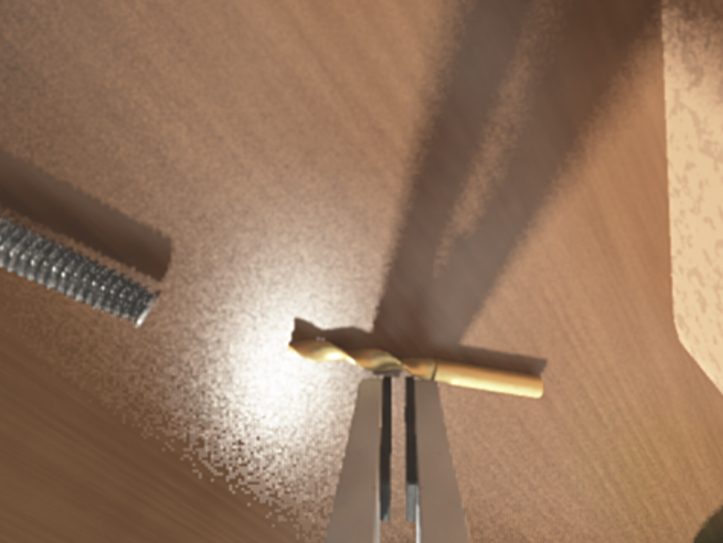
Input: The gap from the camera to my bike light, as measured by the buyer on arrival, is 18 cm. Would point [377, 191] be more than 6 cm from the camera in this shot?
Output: yes
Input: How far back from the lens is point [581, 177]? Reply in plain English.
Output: Roughly 8 cm from the viewpoint.
